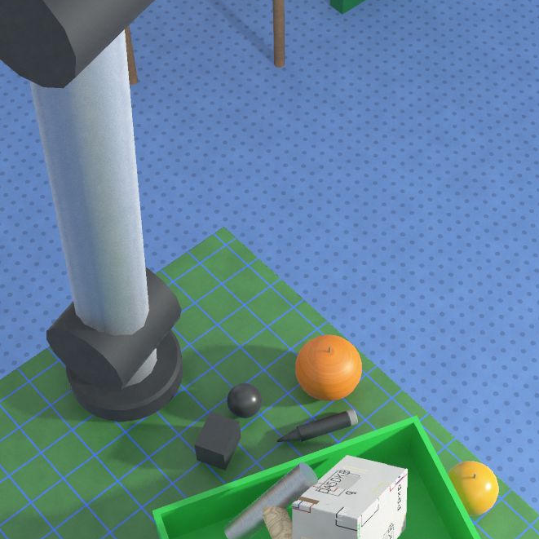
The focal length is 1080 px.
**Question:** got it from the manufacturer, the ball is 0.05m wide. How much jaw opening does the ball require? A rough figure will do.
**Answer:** 0.05m.

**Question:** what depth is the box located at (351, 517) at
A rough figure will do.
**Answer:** 1.32m.

